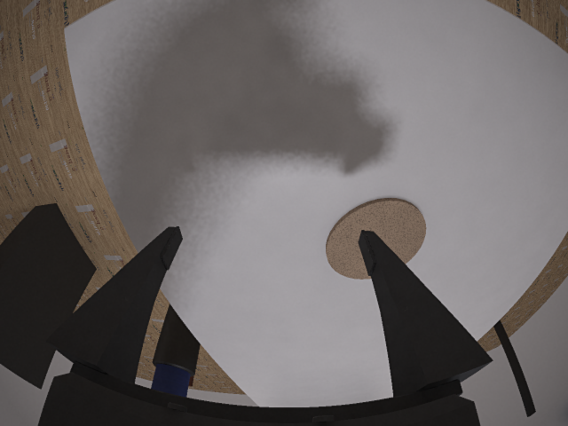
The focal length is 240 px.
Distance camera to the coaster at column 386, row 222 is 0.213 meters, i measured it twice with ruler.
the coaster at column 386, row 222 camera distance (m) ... 0.213
